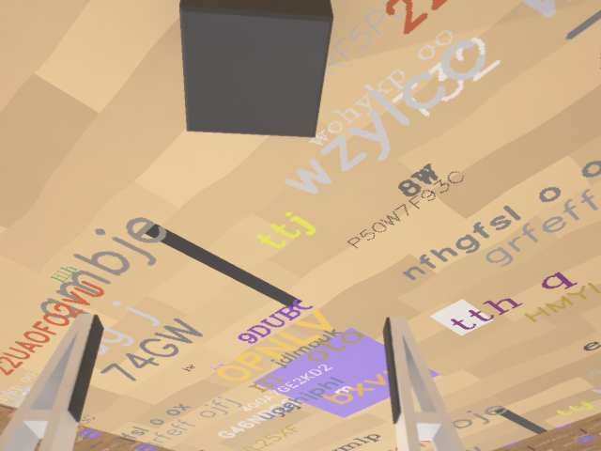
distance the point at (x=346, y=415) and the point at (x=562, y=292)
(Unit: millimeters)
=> 224 mm
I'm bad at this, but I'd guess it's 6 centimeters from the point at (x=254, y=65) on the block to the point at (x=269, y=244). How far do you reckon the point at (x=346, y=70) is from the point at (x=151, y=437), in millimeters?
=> 410 mm
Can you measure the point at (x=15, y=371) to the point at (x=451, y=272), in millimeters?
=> 322 mm
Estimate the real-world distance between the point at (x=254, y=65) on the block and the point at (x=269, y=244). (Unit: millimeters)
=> 151 mm
